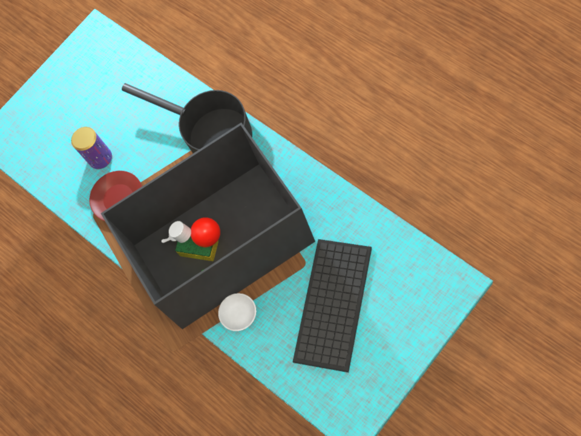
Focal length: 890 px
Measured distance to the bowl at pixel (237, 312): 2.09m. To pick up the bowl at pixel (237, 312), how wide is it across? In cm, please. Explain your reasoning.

Distance = 209.0 cm, as given
Endpoints: (218, 312), (255, 312)
Span in pixels = 255 - 218 = 37 px
True span = distance * span in pixels / focal length = 209.0 * 37 / 890 = 8.7 cm
